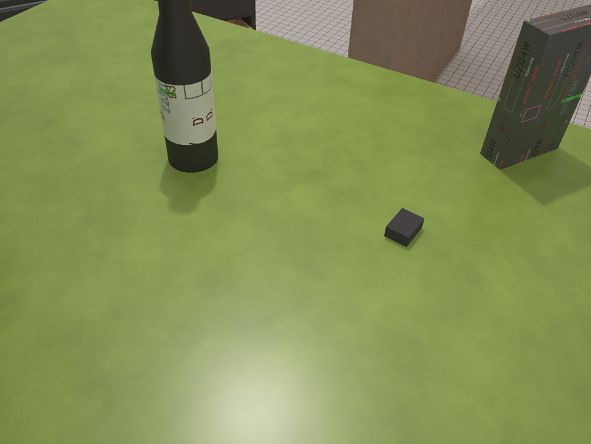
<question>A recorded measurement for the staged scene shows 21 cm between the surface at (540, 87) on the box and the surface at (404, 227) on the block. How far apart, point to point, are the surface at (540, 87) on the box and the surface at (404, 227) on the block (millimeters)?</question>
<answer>210 mm.</answer>
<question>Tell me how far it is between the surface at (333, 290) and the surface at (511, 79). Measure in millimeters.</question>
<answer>302 mm.</answer>
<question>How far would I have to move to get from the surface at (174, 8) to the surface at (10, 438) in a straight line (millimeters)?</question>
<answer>384 mm.</answer>
